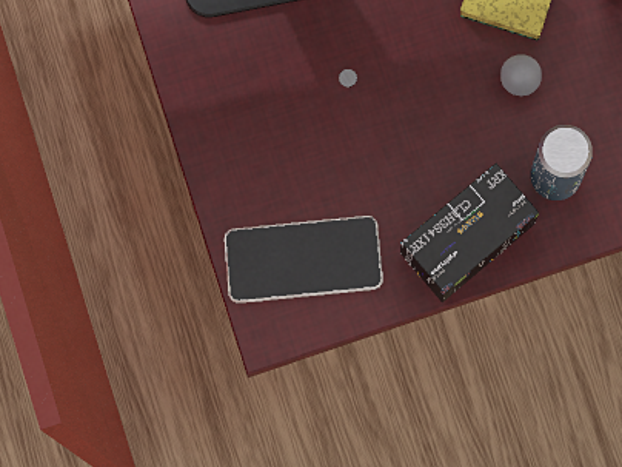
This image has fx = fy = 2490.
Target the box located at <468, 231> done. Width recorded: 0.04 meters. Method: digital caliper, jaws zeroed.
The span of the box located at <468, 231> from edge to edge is 0.04 meters.
